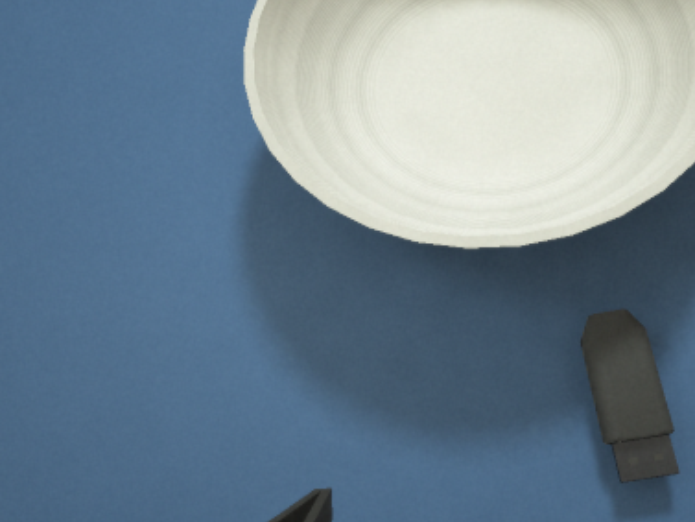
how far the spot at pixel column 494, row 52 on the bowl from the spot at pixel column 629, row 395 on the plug 0.119 m or so.
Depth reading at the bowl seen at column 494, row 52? About 0.192 m from the camera.
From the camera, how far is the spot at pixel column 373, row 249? The camera is 0.183 m from the spot at pixel column 373, row 249.
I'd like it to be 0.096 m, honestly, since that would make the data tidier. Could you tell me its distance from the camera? Close to 0.183 m.
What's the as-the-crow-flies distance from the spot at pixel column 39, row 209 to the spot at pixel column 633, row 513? 0.205 m or so.
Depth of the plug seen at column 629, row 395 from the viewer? I'd say 0.139 m.
